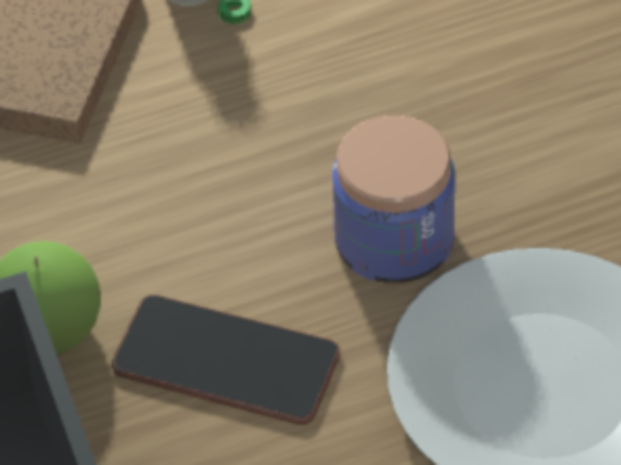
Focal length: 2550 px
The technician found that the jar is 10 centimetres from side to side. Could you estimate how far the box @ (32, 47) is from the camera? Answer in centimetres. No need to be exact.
234 centimetres
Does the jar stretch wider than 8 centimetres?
Yep
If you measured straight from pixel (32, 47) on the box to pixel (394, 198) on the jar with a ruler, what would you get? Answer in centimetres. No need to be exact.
42 centimetres
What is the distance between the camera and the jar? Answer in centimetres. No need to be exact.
210 centimetres
